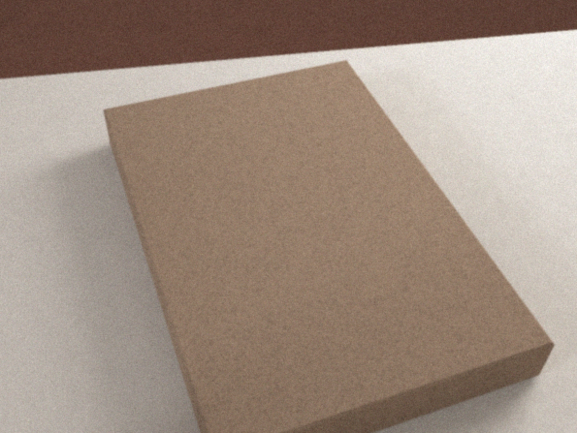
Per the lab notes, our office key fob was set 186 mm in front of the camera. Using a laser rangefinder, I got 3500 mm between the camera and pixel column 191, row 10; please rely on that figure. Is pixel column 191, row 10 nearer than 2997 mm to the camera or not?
No

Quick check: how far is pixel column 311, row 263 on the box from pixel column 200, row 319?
56 mm

